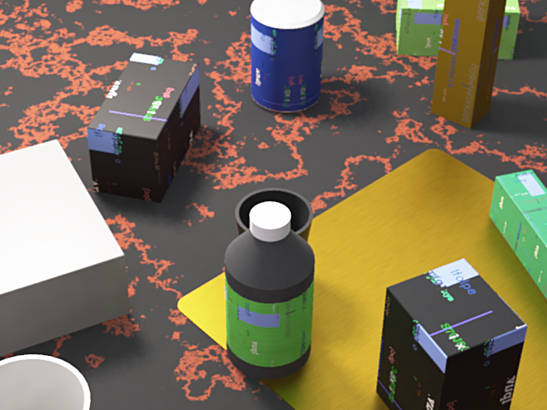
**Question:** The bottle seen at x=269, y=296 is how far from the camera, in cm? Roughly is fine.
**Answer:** about 88 centimeters

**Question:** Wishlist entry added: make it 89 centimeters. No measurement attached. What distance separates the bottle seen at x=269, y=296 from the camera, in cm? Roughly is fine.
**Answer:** about 88 centimeters

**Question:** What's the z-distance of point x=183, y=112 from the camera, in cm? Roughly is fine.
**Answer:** about 113 centimeters

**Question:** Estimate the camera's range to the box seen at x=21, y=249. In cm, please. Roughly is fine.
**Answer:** about 96 centimeters

